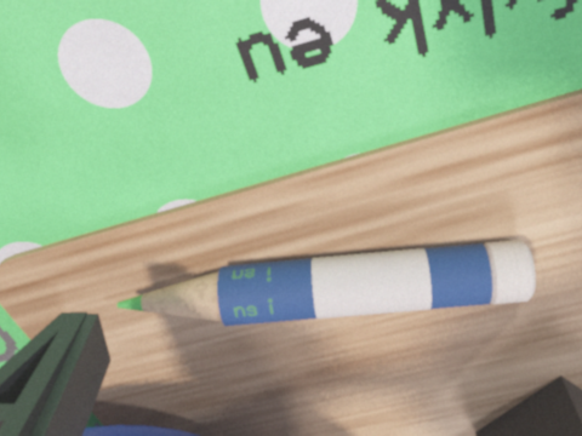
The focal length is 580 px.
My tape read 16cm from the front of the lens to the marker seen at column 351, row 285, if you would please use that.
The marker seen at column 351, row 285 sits 16cm from the camera.
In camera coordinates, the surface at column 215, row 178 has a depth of 16.4cm.
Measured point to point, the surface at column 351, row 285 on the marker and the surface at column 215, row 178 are 4.8cm apart.
